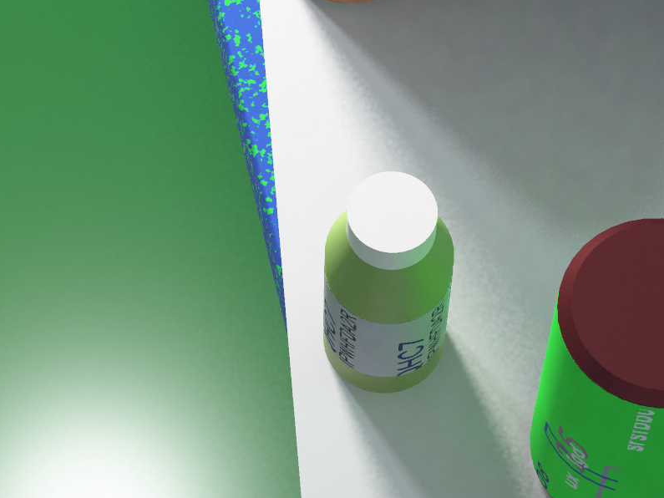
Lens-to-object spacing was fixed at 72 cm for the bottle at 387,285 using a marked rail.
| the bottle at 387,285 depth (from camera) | 72 cm |
